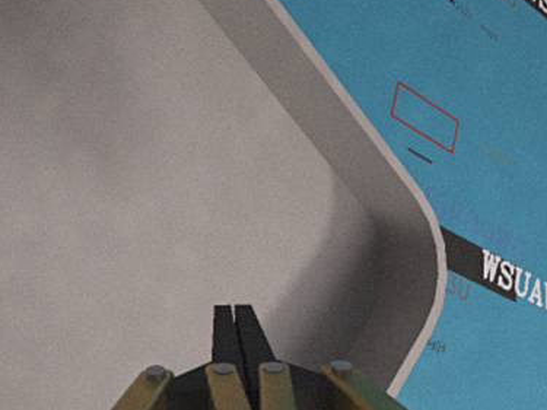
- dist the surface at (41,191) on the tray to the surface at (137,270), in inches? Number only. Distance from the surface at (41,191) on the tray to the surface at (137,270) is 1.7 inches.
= 1.7
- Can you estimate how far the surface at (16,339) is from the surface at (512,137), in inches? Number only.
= 11.2
